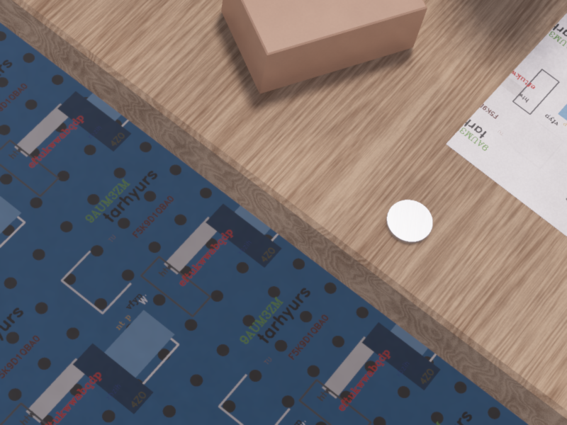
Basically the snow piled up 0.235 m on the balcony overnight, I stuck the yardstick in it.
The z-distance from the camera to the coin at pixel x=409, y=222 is 0.554 m.
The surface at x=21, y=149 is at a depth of 1.432 m.
